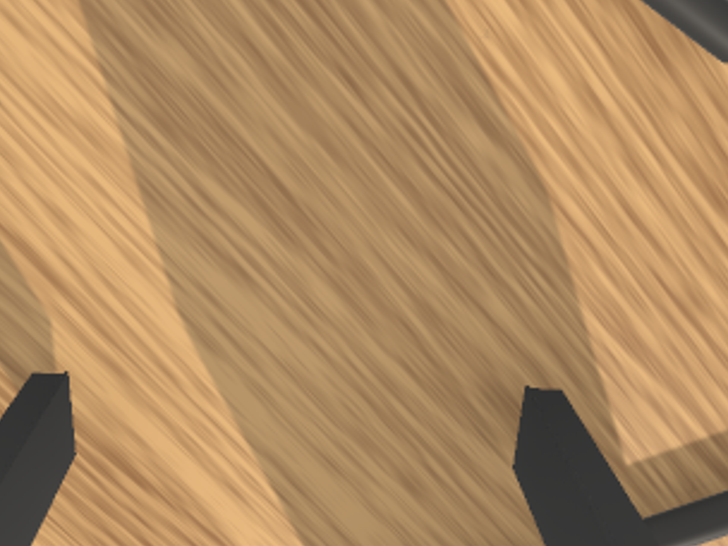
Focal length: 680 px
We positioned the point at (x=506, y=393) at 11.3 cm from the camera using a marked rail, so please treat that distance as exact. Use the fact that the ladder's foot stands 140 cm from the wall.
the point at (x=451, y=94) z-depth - 9.4 cm.
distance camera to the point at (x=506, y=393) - 11.3 cm.
